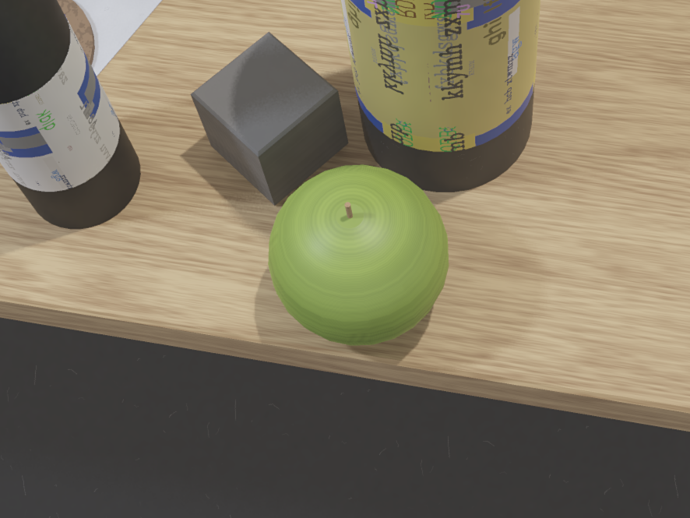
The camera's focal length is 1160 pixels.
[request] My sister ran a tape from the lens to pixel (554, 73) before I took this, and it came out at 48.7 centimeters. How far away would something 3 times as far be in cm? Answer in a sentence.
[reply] Going by the figure you gave, it's 146.1 centimetres.
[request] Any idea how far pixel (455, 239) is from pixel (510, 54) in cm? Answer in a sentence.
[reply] As the crow flies, pixel (455, 239) to pixel (510, 54) is 8.8 centimetres.
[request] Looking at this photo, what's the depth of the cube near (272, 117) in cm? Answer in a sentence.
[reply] In camera coordinates, the cube near (272, 117) has a depth of 44.3 centimetres.
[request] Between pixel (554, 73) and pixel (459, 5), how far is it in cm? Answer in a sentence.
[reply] A straight line from pixel (459, 5) to pixel (554, 73) would be 13.7 centimetres long.
